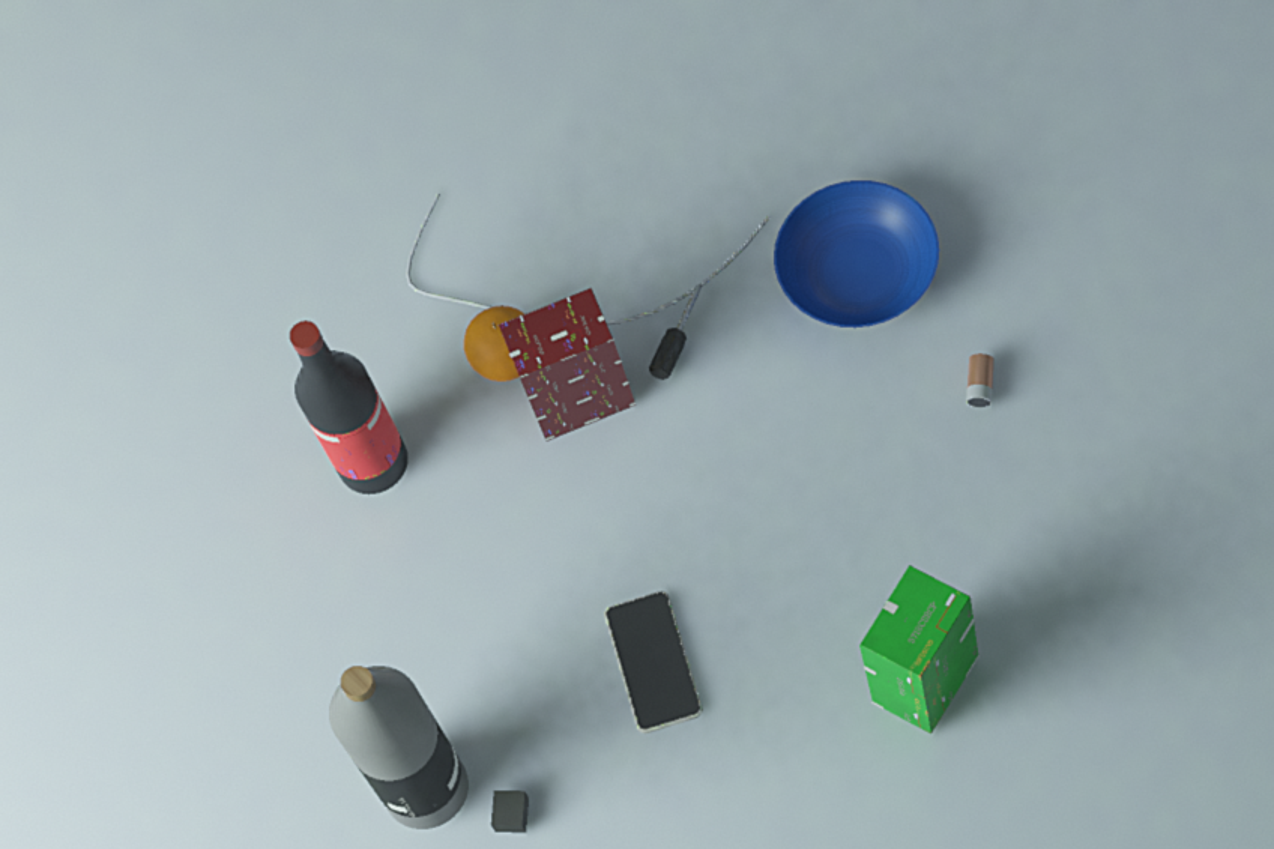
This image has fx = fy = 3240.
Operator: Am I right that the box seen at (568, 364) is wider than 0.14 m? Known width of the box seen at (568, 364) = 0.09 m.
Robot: no
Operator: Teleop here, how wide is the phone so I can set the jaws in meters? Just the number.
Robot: 0.06
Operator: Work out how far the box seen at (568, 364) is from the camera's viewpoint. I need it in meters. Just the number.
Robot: 2.94
